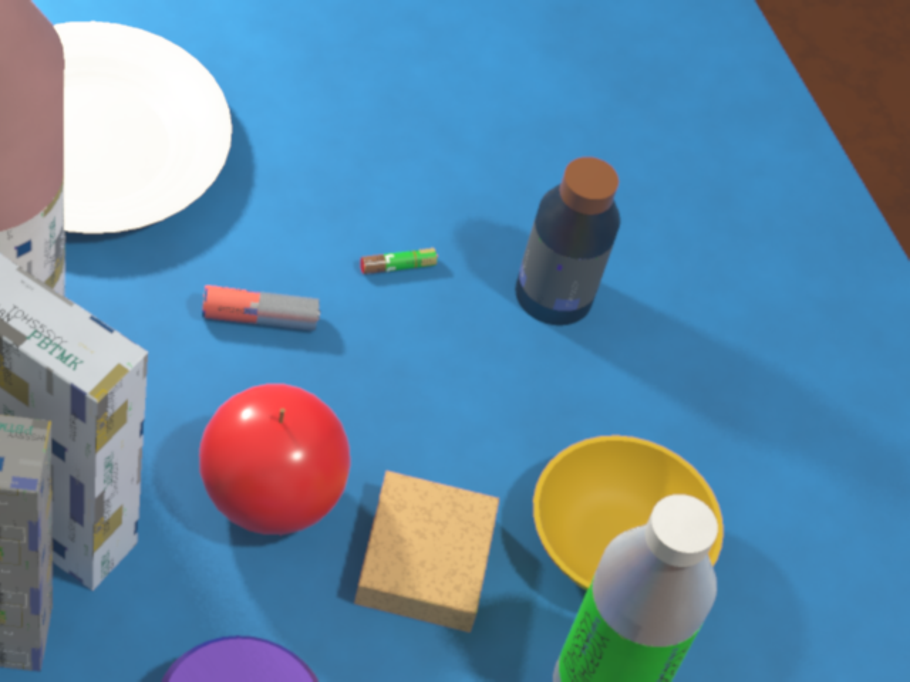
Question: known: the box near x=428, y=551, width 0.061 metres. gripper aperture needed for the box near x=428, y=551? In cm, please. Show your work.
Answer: Actual size ≈ 6.1 cm, as given
Answer: 6.1 cm
